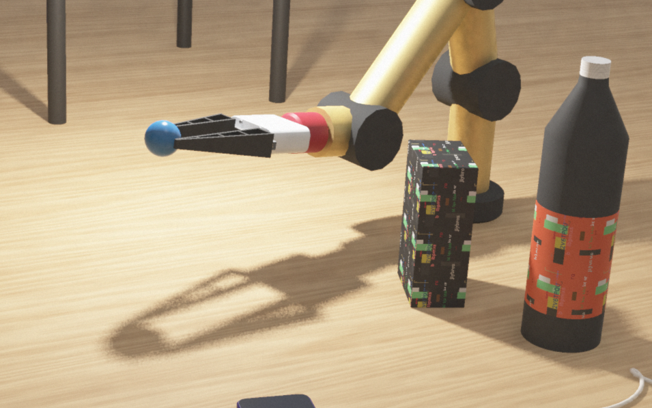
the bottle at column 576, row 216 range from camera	1.41 m
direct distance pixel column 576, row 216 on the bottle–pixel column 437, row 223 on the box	0.17 m
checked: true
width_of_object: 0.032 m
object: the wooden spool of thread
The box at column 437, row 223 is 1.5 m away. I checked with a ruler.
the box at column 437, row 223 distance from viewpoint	1.5 m
